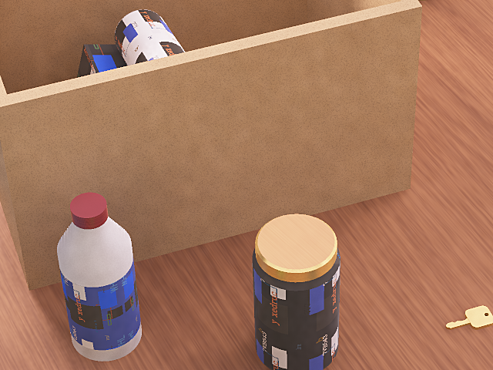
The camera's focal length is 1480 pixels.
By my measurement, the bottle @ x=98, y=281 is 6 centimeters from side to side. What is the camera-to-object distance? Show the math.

True size ~ 6.0 cm, as given
Endpoints: (62, 281), (134, 272)
Size in pixels = sqrt((134 - 62)**2 + (281 - 272)**2) = 73 px
Distance = focal length * true size / size in pixels = 1480 * 6.0 / 73 = 121.6 cm
